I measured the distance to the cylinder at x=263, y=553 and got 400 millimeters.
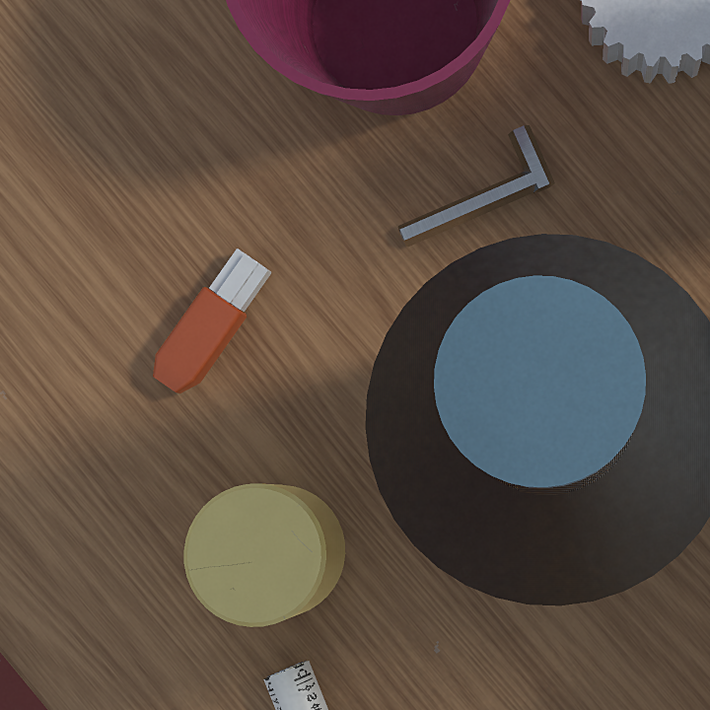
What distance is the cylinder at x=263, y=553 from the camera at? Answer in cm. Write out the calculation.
Distance from the camera = 40.0 cm (given)
So the depth is 40.0 cm.
